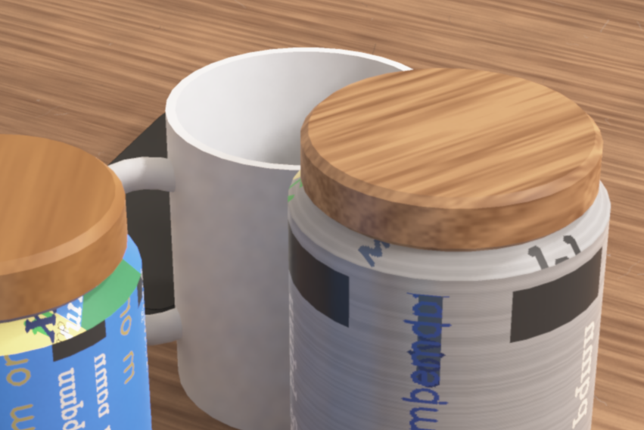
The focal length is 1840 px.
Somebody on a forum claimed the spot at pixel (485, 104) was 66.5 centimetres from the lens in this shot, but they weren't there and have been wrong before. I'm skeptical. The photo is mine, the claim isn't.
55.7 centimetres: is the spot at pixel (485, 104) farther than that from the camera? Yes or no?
No
